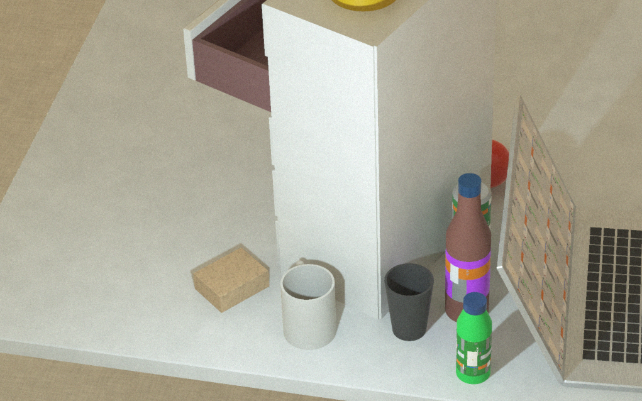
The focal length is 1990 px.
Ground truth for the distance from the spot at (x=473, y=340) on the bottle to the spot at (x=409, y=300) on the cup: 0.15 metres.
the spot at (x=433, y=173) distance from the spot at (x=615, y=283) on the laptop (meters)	0.41
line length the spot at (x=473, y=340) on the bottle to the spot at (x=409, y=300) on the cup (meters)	0.15
